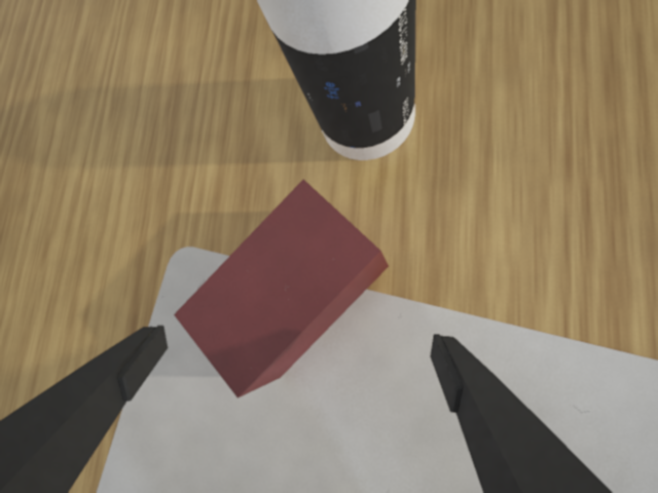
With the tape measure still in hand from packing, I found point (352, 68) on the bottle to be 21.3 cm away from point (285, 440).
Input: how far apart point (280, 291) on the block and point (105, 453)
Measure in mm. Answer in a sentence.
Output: In the real scene, point (280, 291) on the block and point (105, 453) are separated by 193 mm, point to point.
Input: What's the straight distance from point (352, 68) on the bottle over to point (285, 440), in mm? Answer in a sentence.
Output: The 3D distance between point (352, 68) on the bottle and point (285, 440) comes to 213 mm.
